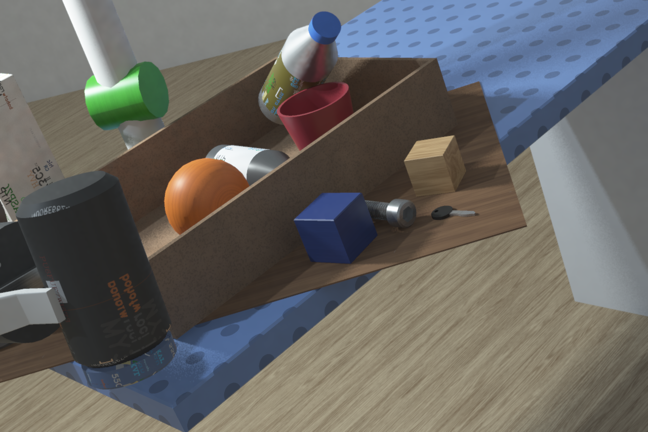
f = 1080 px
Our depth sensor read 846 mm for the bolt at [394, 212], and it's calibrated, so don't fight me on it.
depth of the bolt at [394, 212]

846 mm

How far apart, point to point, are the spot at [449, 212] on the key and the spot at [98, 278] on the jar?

around 350 mm

